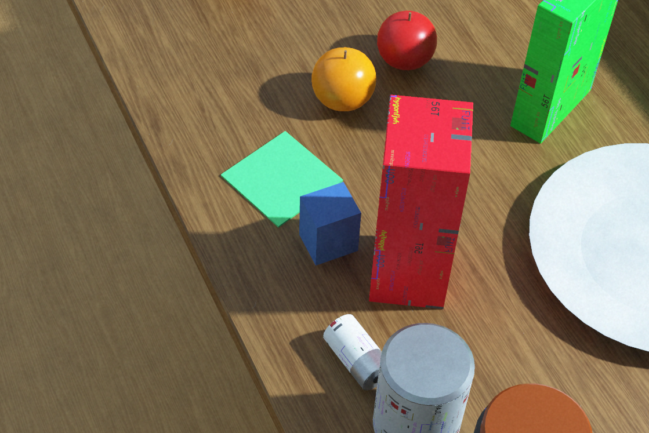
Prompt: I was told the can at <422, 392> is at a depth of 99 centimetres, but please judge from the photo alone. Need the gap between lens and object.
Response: 91 centimetres.

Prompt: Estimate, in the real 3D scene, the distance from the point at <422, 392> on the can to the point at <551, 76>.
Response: 38 centimetres.

